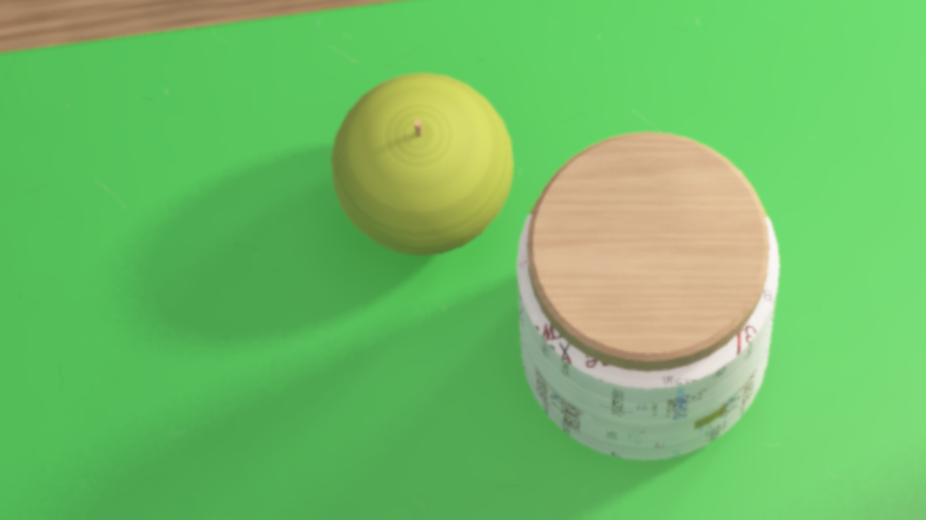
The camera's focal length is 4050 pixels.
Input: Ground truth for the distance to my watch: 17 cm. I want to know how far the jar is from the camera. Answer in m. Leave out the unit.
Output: 1.32
